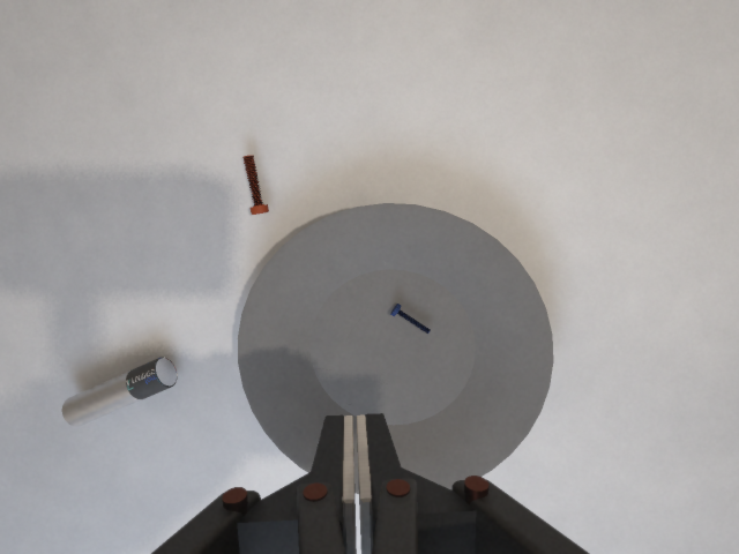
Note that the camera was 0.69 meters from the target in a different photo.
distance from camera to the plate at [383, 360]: 0.24 meters
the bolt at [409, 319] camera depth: 0.23 meters
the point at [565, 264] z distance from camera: 0.22 meters
